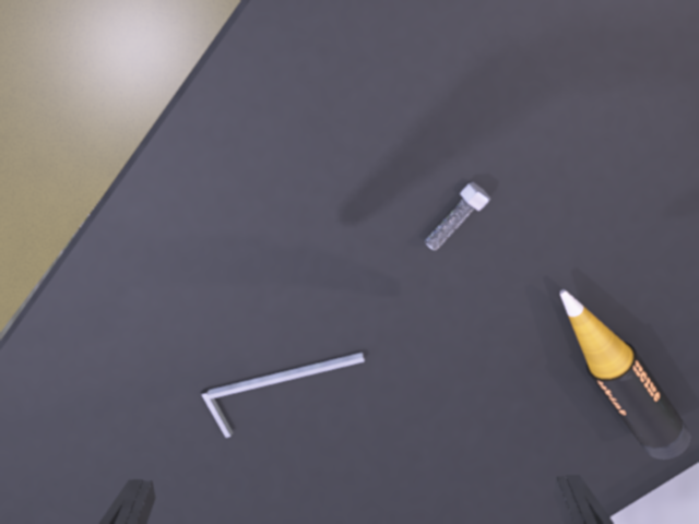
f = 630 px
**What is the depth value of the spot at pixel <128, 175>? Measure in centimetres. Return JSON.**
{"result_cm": 19.6}

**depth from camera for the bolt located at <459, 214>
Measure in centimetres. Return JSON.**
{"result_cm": 19.8}

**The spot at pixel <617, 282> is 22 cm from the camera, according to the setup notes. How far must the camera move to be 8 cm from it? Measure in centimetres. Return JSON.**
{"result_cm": 14}

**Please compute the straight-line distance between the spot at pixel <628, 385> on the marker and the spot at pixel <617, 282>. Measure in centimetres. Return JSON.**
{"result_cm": 3.6}

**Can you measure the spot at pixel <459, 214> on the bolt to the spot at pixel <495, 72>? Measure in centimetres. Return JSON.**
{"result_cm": 4.4}

